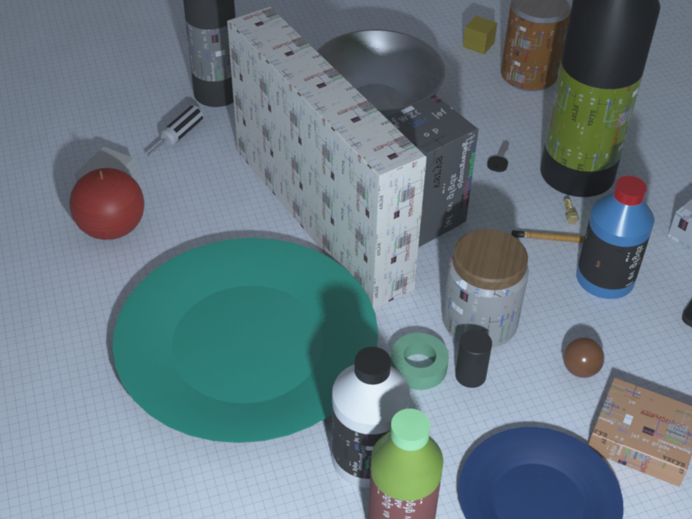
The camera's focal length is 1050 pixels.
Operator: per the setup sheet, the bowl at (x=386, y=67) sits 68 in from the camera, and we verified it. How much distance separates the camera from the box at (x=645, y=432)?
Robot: 48 in.
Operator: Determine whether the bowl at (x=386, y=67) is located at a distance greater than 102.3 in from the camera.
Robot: No.
